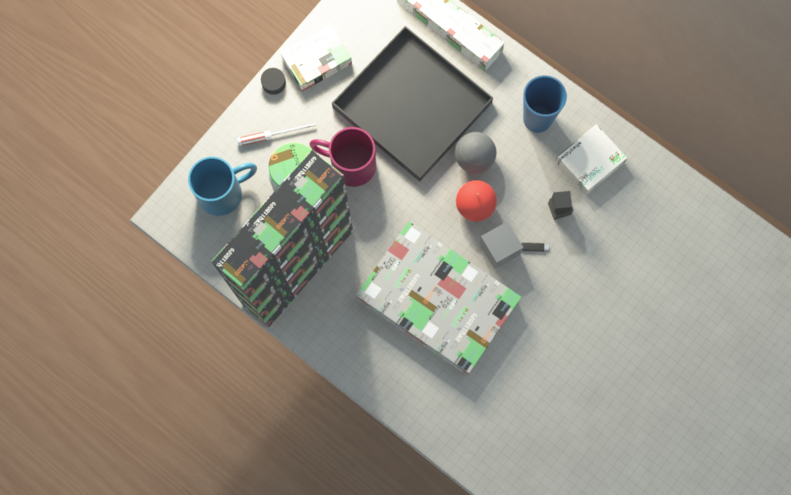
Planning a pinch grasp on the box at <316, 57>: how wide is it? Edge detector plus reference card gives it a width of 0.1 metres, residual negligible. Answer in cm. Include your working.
Actual size: about 10.0 cm (your figure)
Answer: 10.0 cm
